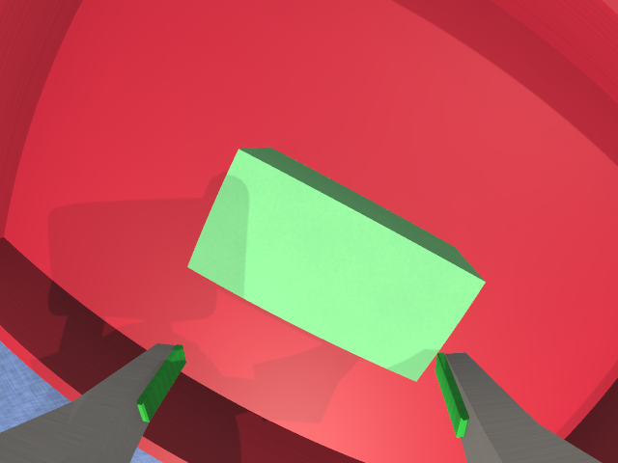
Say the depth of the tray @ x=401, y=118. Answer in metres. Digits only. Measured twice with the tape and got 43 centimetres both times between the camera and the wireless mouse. 0.116
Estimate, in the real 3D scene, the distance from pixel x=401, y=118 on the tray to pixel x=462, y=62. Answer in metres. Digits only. 0.028
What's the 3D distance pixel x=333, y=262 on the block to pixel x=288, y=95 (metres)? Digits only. 0.059
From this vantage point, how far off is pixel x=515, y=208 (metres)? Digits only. 0.117
